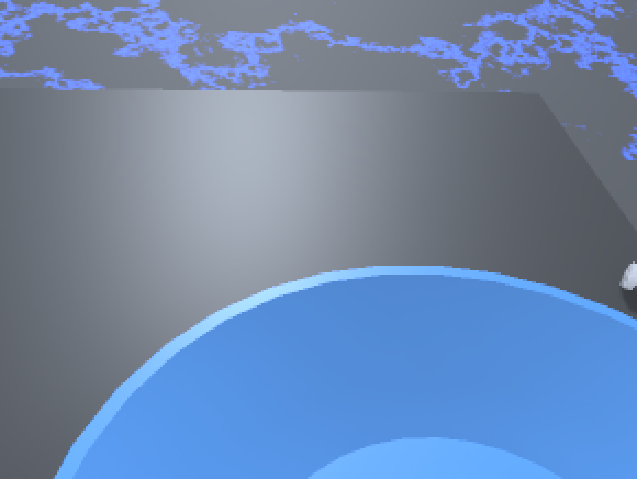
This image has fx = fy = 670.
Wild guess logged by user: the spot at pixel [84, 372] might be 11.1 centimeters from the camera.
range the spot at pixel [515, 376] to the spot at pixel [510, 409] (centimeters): 0.8
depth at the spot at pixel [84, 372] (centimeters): 15.4
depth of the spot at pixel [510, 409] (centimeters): 15.2
